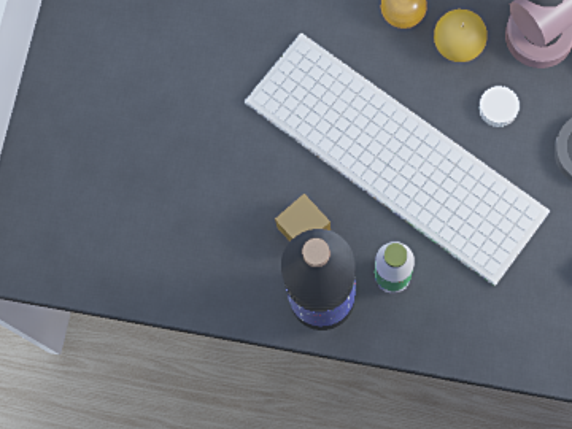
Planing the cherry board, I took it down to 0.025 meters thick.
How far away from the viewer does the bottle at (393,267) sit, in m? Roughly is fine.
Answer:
1.6 meters.
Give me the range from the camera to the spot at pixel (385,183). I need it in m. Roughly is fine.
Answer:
1.8 meters.
